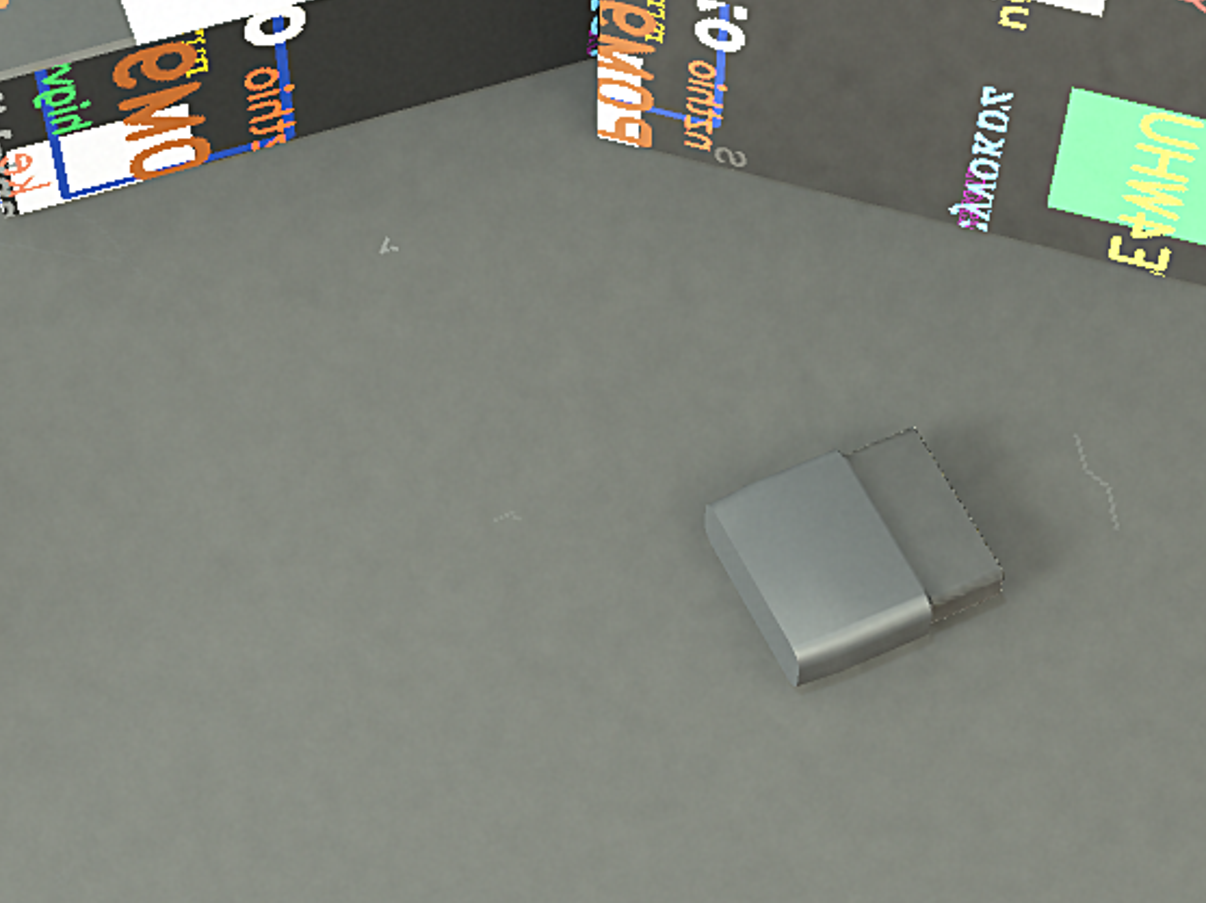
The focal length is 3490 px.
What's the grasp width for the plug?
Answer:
About 3.1 cm
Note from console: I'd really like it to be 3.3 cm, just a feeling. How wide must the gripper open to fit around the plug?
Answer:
About 3.1 cm
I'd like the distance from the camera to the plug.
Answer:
About 43.8 cm
